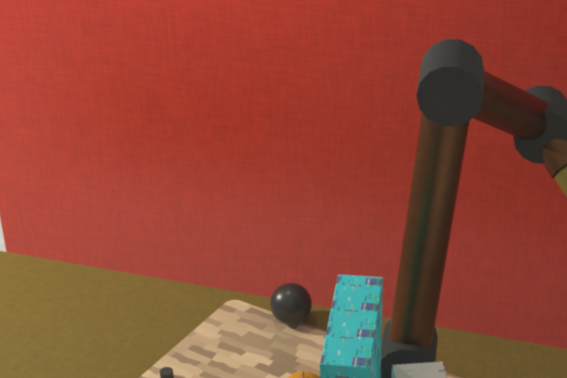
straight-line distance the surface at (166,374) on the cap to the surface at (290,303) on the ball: 22 centimeters
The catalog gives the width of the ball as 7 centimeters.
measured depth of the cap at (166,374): 181 centimeters
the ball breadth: 7 centimeters
